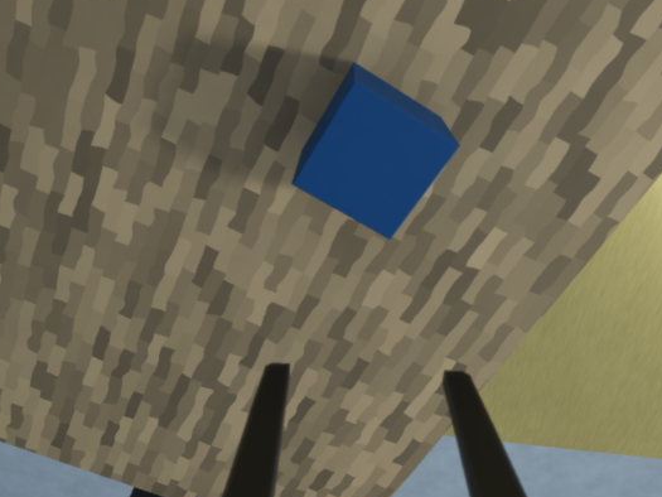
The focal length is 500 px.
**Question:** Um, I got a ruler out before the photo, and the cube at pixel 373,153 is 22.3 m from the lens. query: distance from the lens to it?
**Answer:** 22.3 m can't be right. It looks like about 22.3 centimetres.

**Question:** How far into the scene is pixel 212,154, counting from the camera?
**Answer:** Roughly 28.4 centimetres from the viewpoint.

